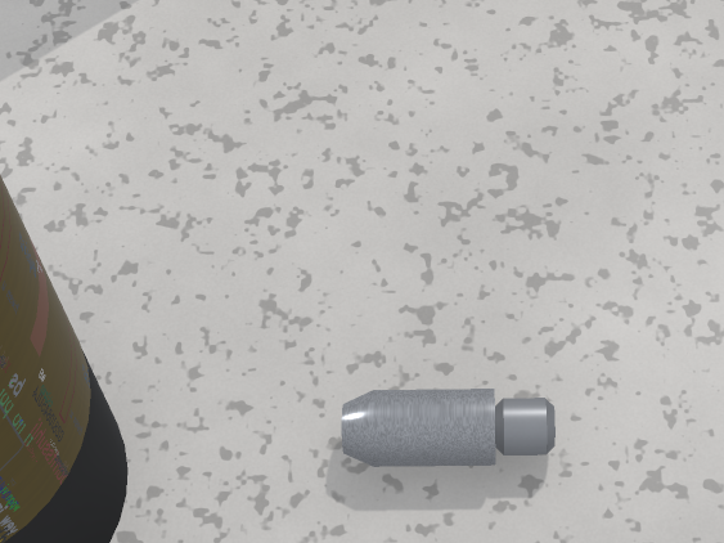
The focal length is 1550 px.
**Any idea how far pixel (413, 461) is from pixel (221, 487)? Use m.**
0.047

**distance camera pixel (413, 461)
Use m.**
0.359

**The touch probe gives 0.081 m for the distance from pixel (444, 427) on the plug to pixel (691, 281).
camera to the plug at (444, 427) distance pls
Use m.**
0.353

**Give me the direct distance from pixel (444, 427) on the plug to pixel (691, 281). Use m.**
0.081

